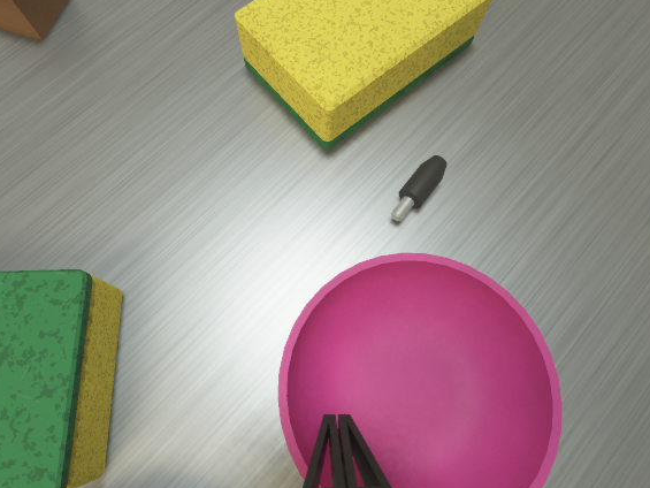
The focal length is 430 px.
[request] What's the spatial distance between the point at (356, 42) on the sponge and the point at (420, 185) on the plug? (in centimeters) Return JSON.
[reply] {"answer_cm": 6.5}
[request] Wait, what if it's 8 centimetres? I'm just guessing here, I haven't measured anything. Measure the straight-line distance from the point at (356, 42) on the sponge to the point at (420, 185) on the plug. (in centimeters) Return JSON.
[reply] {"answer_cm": 6.5}
